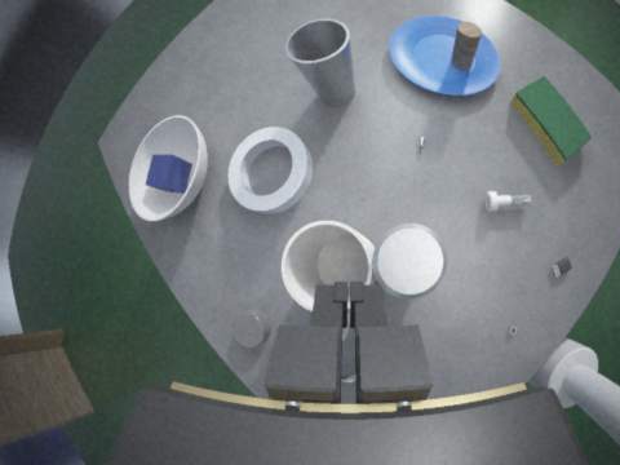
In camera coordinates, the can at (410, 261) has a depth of 176 millimetres.
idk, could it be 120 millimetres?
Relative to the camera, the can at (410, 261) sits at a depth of 176 millimetres.
